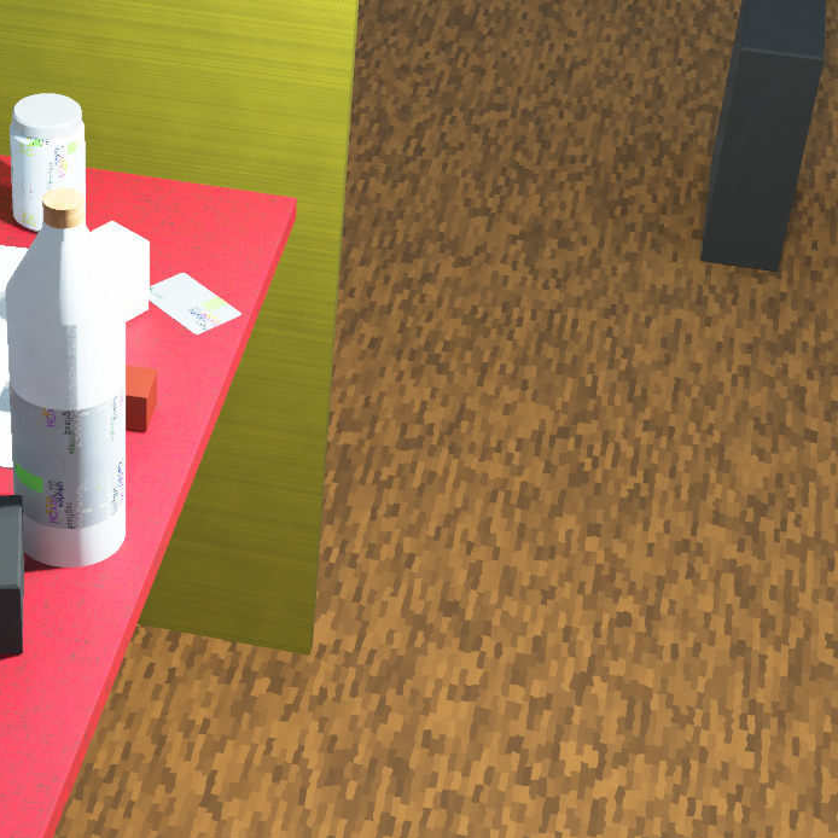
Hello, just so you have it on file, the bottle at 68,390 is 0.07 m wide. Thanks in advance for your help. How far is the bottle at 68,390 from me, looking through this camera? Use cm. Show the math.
True span = 7.0 cm (from the question)
Edges: (9, 377), (124, 377)
Span in pixels = 124 − 9 = 115 px
Focal length ≈ 2170 px
Distance = focal length × true span ÷ span in pixels = 2170 × 7.0 ÷ 115 = 132.1 cm
